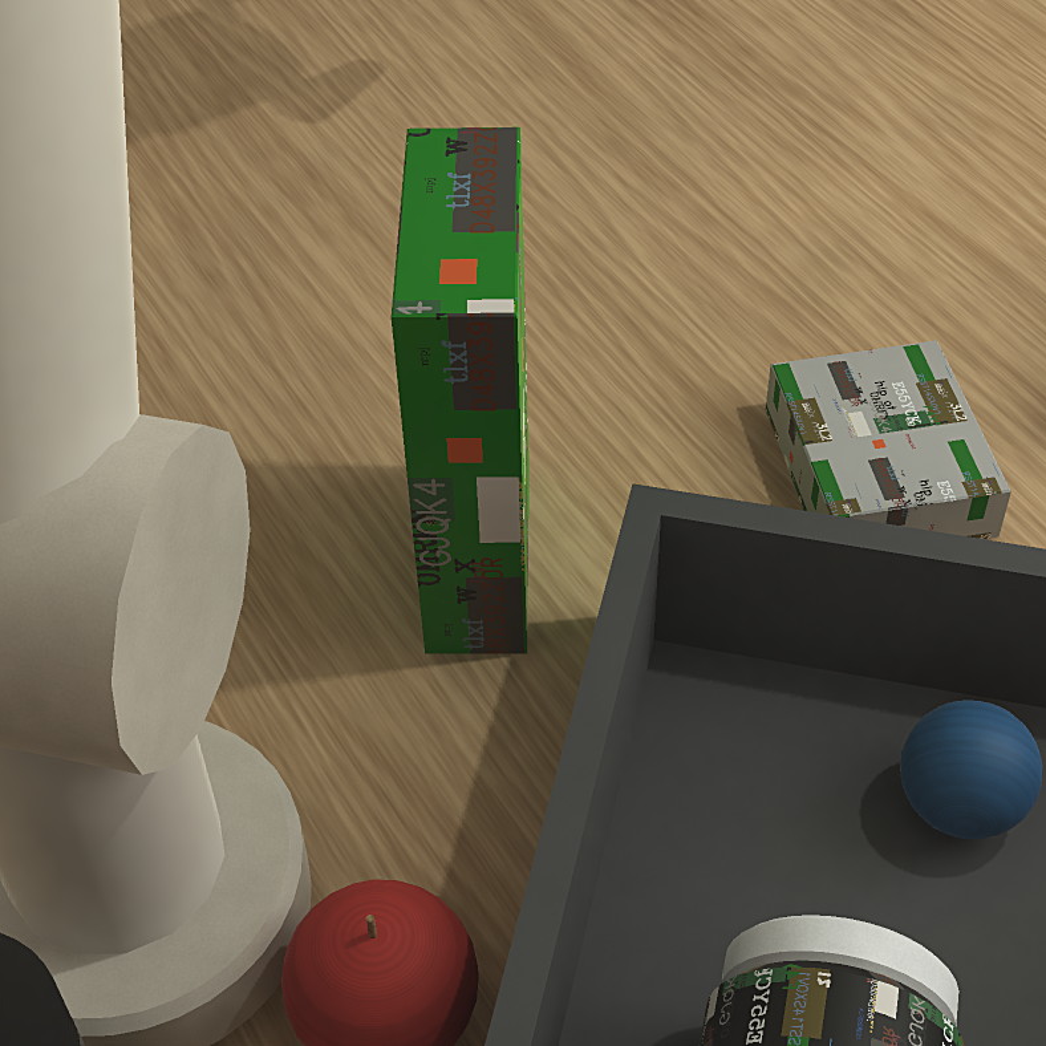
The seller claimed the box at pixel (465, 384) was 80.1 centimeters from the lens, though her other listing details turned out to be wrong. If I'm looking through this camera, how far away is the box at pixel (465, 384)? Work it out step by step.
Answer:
Actual size ≈ 4.1 cm
Edge pixels: (399, 392), (526, 389)
Size in pixels = √((526 − 399)² + (392 − 389)²) = 127 px
Focal length ≈ 1800 px
Distance = focal length × actual size ÷ size in pixels = 1800 × 4.1 ÷ 127 = 58.1 cm
